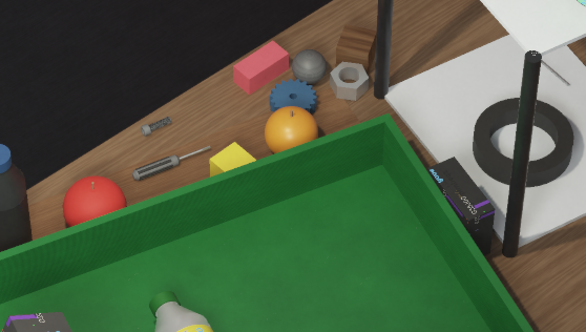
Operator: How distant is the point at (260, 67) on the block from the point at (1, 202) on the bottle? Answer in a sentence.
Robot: Measured point to point, the point at (1, 202) on the bottle and the point at (260, 67) on the block are 0.38m apart.
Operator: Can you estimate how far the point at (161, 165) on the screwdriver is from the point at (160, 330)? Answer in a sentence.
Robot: In the real scene, the point at (161, 165) on the screwdriver and the point at (160, 330) are separated by 0.26m, point to point.
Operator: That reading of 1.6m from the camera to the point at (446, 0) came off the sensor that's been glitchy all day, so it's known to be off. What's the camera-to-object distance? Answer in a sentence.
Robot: Along the camera's viewing axis, the point at (446, 0) is 2.86m out.
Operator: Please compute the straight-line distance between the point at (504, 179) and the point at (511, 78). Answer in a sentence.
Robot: Between the point at (504, 179) and the point at (511, 78), the distance is 0.16m.
